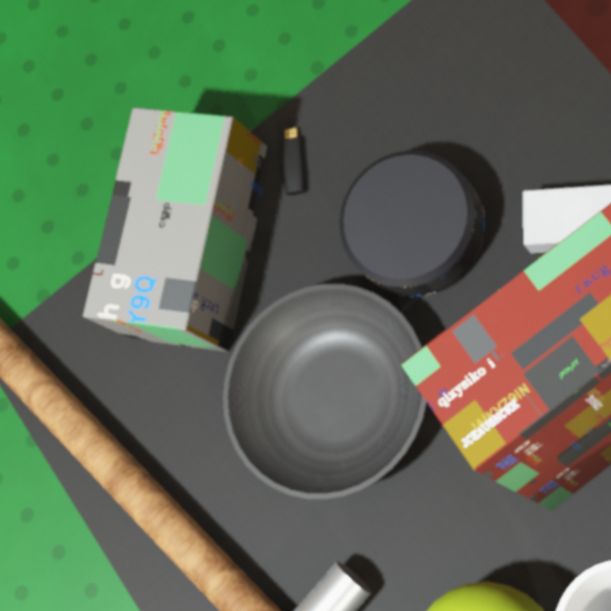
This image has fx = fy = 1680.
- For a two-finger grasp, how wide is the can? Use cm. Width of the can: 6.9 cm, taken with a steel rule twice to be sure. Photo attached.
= 6.9
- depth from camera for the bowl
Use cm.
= 80
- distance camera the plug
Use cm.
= 84
